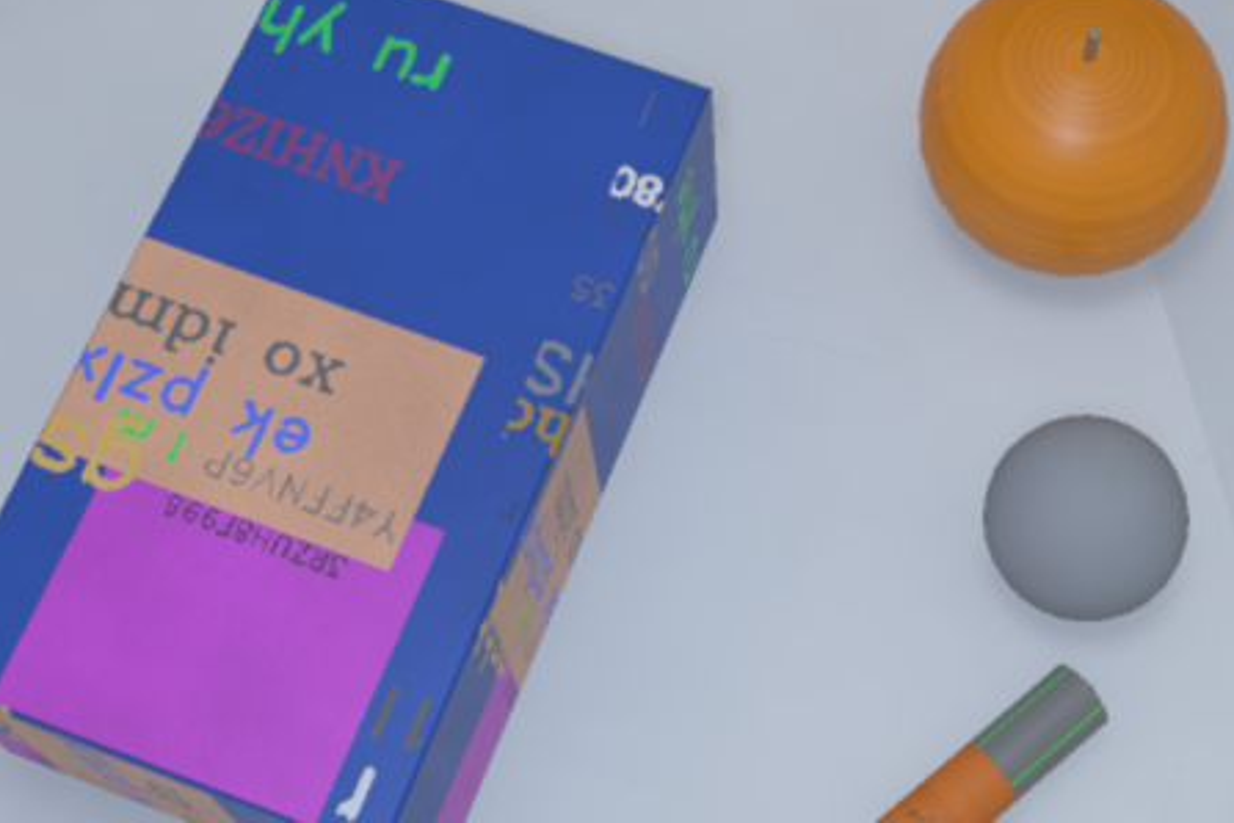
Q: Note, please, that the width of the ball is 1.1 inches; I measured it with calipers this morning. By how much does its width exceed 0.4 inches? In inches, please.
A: 0.7 inches.
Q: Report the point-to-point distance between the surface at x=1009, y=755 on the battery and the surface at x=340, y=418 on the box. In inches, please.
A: ~4 inches.
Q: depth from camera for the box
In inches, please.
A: ~13 inches.
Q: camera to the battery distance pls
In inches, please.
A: ~13.7 inches.
